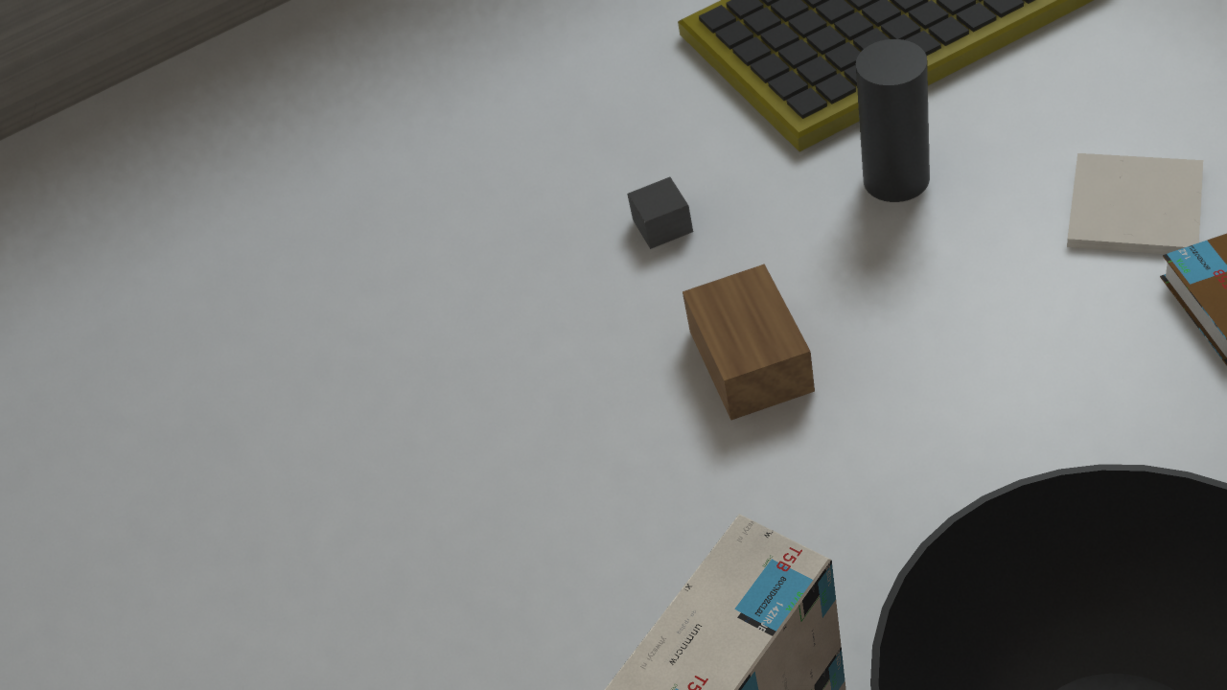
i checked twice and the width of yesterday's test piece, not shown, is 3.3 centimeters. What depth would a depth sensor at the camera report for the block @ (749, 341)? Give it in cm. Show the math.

Actual span: about 4.7 cm
Opposite edges: (704, 361), (794, 320)
Span in pixels = sqrt((794 - 704)^2 + (361 - 320)^2) = 99 px
Focal length: about 1660 px
Distance = focal length * actual span / span in pixels = 1660 * 4.7 / 99 = 78.8 cm
